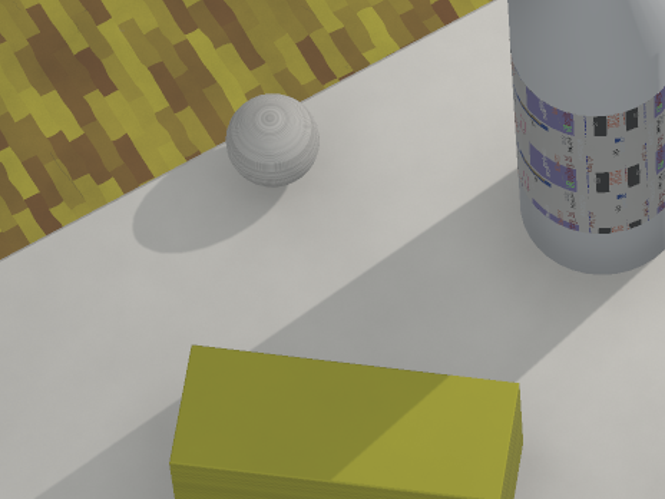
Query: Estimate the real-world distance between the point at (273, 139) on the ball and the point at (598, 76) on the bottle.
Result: Around 0.22m.
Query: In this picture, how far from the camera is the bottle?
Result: Around 3.31m.
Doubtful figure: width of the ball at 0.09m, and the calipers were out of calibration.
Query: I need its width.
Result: Around 0.04m.
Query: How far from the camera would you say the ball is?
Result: Around 3.46m.
